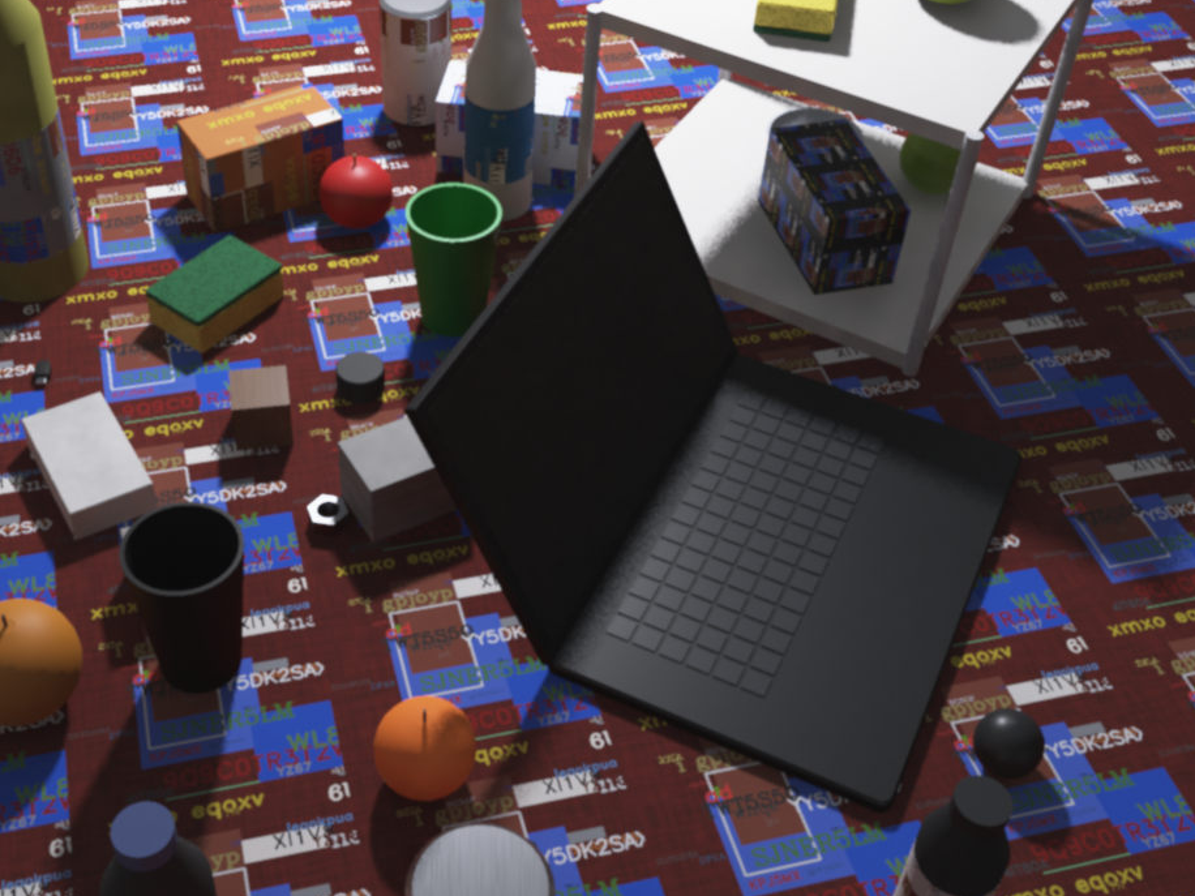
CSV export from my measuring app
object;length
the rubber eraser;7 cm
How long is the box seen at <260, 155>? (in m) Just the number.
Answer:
0.14
